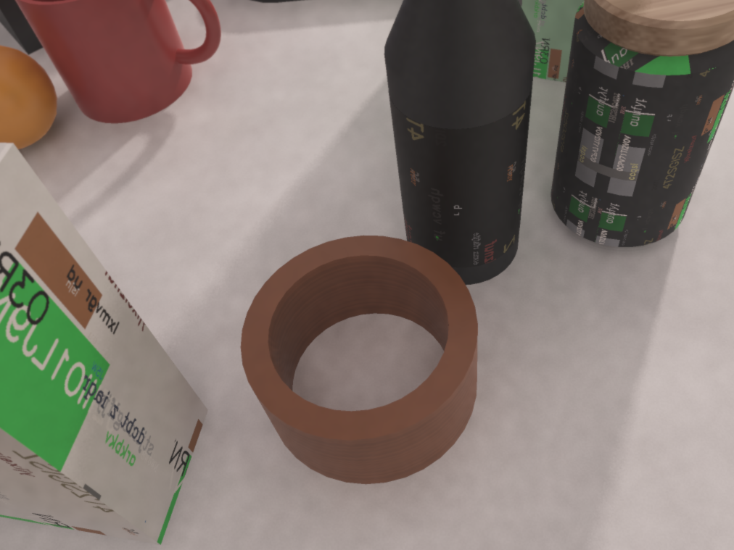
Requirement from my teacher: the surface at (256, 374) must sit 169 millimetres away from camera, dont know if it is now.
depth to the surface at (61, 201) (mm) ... 419
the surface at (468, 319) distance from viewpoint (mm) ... 274
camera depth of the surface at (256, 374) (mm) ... 271
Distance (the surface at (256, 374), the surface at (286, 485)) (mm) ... 56
